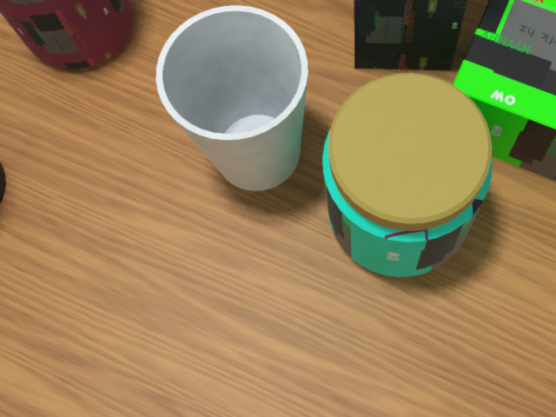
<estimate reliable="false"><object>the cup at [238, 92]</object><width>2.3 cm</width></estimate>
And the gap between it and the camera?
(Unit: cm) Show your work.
Actual size ≈ 9.0 cm
Endpoints: (187, 21), (299, 150)
Apparent size = sqrt((299 - 187)^2 + (150 - 21)^2) = 171 px
Focal length ≈ 750 px
Distance = focal length * actual size / apparent size = 750 * 9.0 / 171 = 39.5 cm
